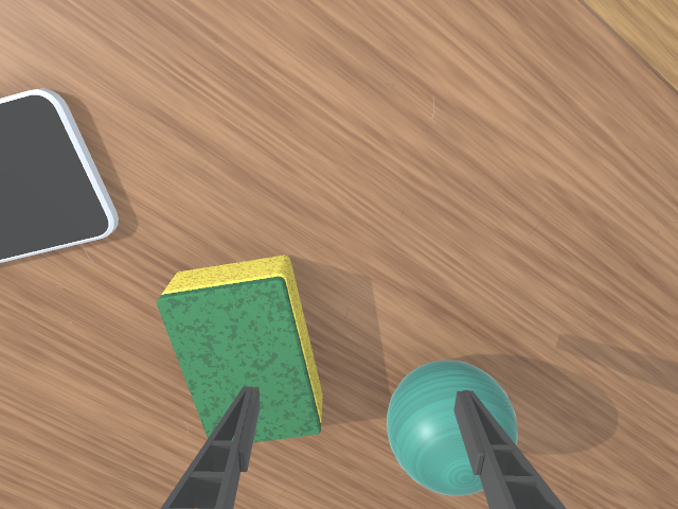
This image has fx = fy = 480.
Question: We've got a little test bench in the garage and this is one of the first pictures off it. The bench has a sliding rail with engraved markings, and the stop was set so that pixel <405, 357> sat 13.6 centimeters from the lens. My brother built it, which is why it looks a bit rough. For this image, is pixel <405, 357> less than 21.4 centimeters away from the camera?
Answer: yes

